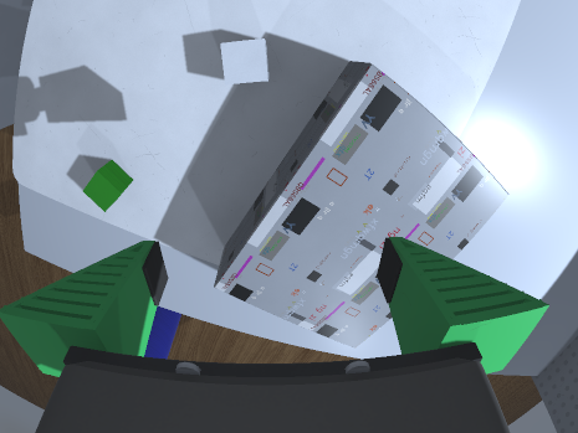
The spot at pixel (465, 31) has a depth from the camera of 17 cm.
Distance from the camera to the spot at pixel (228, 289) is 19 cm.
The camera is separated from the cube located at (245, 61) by 15 cm.
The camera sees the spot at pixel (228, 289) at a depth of 19 cm.
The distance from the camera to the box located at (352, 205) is 16 cm.
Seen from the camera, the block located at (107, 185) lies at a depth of 18 cm.
